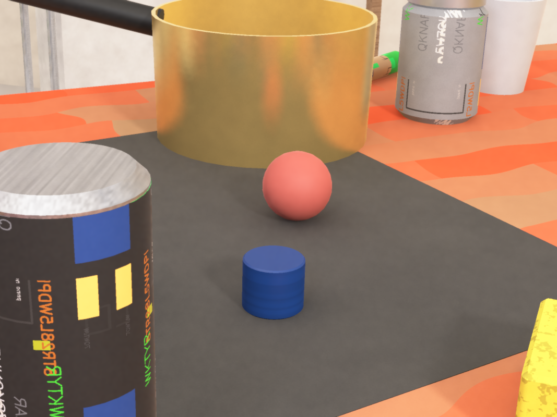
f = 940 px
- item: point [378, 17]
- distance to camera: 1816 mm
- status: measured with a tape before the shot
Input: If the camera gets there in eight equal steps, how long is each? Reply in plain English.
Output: Going by the figure you gave, it's 227 mm.
